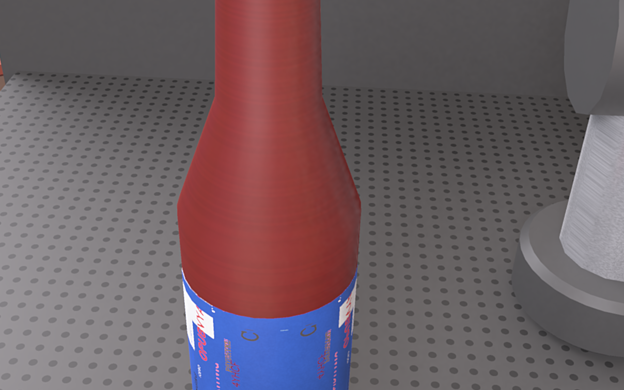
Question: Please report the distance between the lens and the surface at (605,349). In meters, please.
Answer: 0.391

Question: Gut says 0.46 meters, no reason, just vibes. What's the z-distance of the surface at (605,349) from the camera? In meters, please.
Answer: 0.391

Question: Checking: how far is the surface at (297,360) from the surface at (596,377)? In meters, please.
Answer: 0.191

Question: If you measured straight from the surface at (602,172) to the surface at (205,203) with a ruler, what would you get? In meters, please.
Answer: 0.212

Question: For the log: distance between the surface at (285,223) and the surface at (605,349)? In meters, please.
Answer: 0.229

